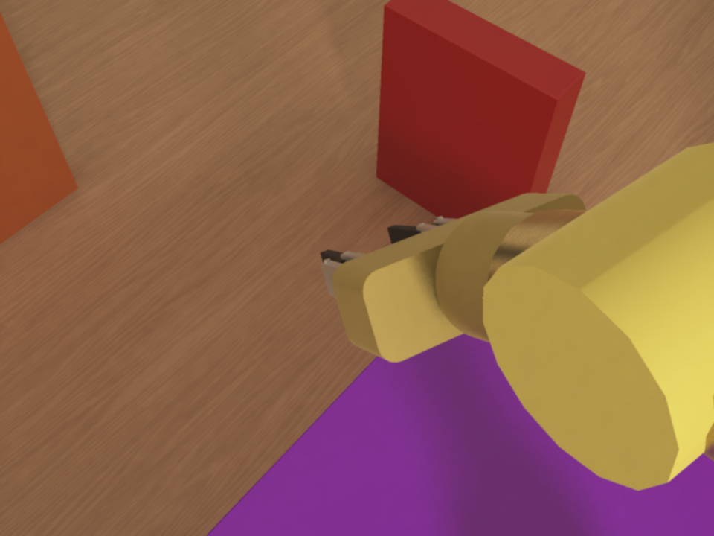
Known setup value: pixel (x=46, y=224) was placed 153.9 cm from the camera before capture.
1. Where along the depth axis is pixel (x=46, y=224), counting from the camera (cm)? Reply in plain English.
That's 153.9 cm.
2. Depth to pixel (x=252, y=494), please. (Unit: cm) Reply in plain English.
It's 70.1 cm away.
